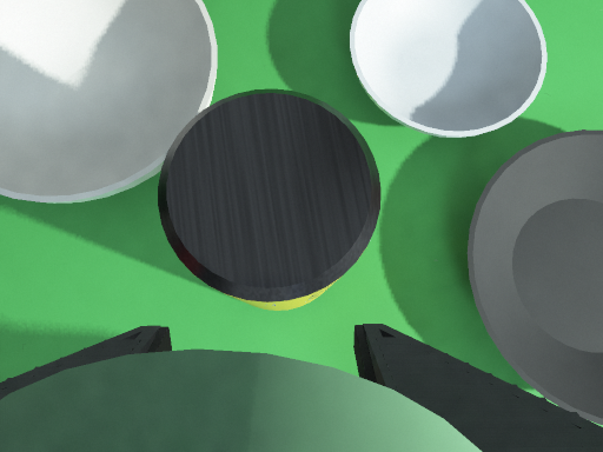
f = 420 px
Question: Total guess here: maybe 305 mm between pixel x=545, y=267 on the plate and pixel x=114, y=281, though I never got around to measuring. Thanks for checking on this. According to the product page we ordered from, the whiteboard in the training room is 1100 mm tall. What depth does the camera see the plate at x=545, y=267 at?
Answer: About 239 mm

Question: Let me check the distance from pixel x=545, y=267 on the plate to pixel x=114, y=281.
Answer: About 245 mm

